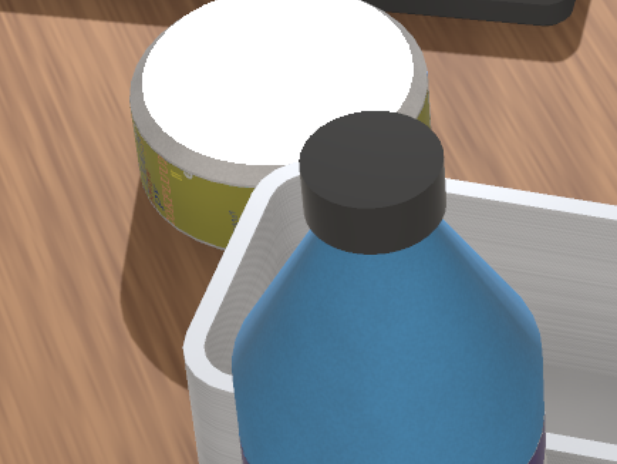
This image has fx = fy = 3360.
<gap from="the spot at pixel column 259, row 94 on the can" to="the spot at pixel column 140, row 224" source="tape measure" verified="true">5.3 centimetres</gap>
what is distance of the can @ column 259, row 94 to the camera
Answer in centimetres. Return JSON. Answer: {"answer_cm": 95.3}
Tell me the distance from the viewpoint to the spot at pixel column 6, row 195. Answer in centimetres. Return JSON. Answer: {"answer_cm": 98.2}
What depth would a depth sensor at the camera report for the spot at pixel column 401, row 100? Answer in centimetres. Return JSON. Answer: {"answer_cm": 94.7}
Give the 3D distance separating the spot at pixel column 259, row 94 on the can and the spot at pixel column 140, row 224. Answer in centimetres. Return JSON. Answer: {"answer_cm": 5.3}
